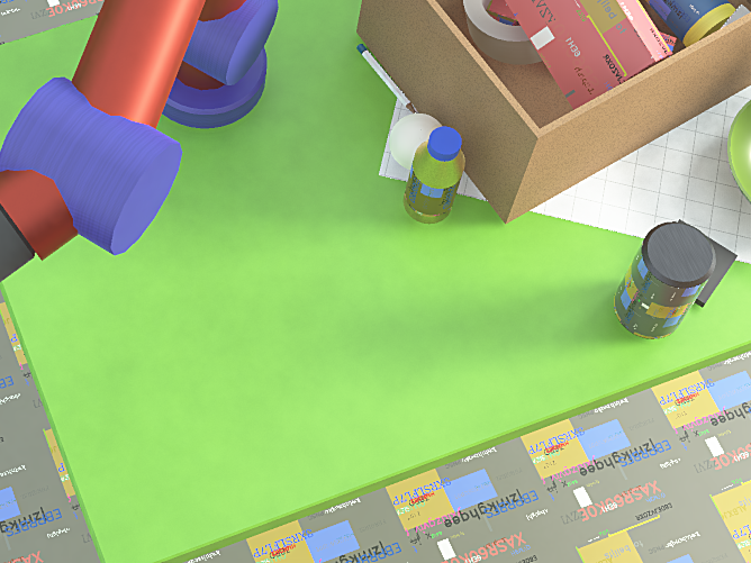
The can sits 5.3 feet from the camera.
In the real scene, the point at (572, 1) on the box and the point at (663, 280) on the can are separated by 0.9 feet, point to point.
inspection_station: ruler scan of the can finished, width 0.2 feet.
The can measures 0.2 feet across.
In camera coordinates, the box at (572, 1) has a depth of 5.3 feet.
